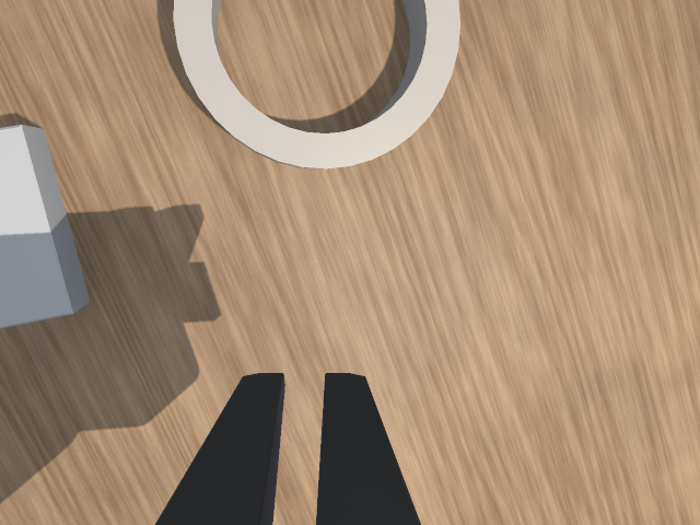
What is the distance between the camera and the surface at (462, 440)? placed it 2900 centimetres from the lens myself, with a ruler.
That 2900 centimetres doesn't fit this picture. I'd estimate 25.8 centimetres.
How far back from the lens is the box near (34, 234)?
About 19.7 centimetres.
